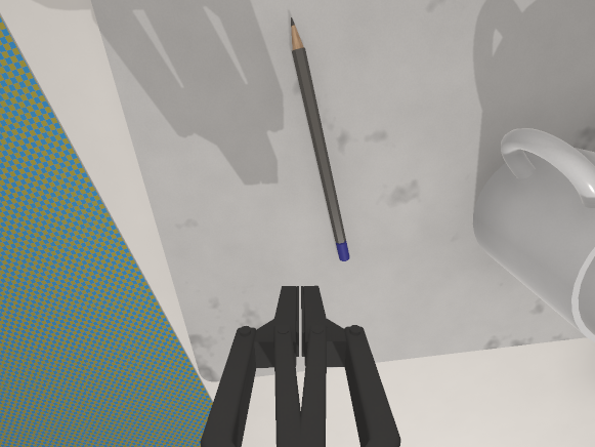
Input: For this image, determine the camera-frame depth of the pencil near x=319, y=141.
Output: ~18.4 centimeters
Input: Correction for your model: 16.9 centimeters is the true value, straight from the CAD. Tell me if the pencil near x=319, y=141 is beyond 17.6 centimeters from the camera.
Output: no
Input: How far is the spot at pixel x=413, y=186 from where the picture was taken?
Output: ~18.8 centimeters
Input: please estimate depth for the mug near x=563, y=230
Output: ~13.6 centimeters
